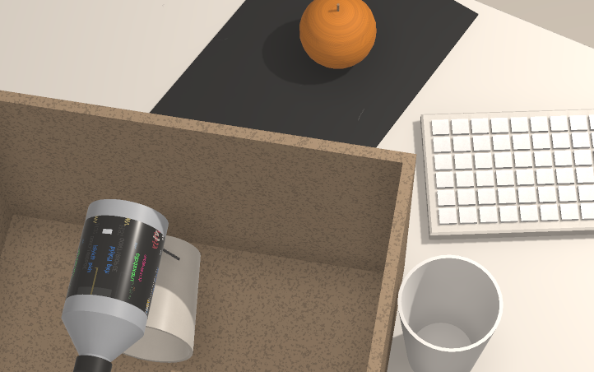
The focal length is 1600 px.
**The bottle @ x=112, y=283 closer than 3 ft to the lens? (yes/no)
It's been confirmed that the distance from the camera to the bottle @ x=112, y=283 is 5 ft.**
No

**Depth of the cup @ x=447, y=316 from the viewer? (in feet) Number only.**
5

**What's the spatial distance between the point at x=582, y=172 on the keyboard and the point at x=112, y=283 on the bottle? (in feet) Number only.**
2

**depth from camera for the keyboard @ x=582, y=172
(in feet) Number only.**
6

